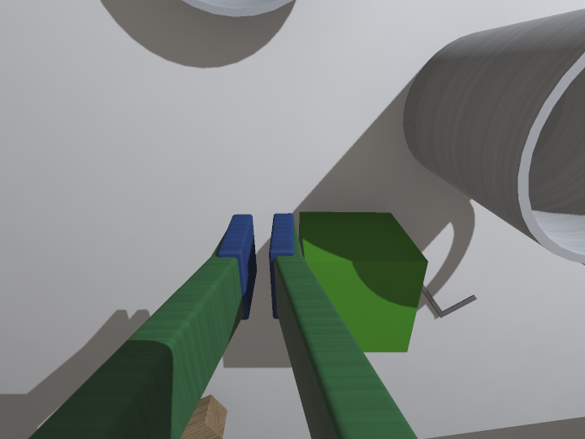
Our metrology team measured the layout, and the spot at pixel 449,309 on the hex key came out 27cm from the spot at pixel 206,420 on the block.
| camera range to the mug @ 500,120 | 13cm |
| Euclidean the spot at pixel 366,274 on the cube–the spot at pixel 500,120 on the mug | 11cm |
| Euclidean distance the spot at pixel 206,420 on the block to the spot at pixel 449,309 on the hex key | 27cm |
